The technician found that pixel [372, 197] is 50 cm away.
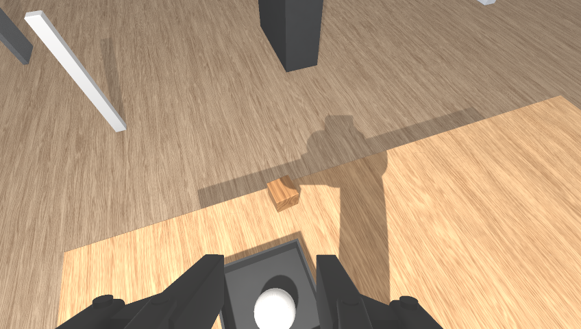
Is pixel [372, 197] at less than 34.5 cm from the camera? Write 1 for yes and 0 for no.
0
